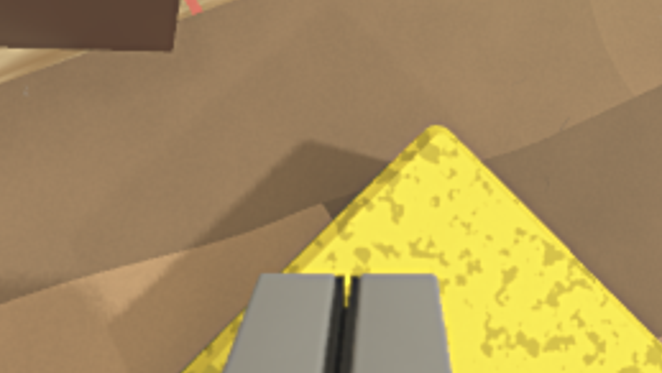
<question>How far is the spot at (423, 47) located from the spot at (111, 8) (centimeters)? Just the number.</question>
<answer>6.5</answer>
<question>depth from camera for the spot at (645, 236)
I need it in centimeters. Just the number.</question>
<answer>21.3</answer>
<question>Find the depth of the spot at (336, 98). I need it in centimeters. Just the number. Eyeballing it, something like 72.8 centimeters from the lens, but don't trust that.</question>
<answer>20.6</answer>
